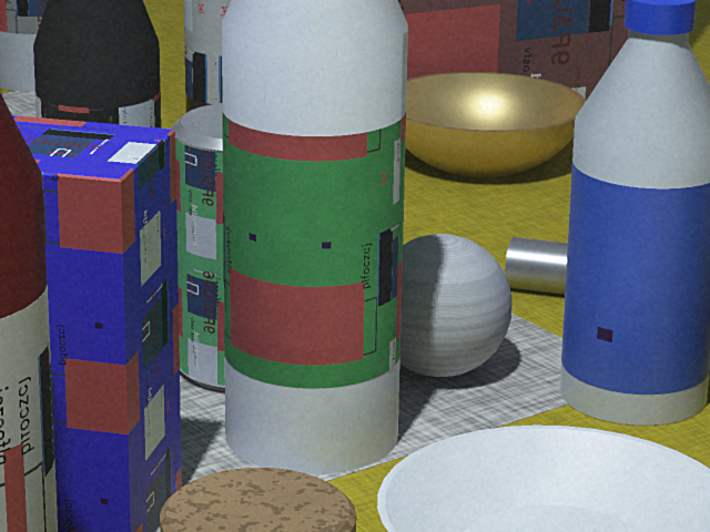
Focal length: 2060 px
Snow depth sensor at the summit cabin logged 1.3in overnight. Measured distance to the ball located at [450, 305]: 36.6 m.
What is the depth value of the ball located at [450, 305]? It looks closer to 36.6in, so I'd double-check that 36.6 m.
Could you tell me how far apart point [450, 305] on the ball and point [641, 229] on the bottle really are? 3.8in
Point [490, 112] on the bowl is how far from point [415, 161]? roughly 2.7in
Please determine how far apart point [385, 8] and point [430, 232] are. Approximately 13.5in.
